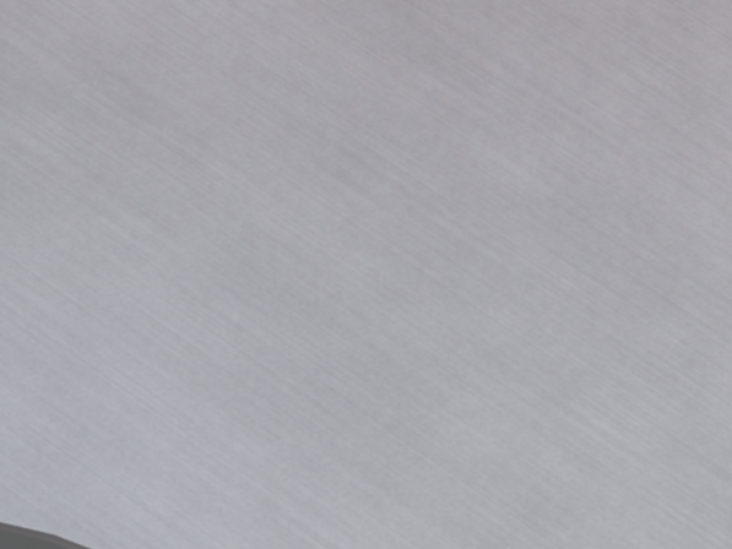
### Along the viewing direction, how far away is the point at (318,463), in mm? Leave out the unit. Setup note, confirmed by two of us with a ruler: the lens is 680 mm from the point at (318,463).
680

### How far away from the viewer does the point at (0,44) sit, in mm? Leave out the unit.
736

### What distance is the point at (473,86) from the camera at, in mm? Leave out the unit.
742

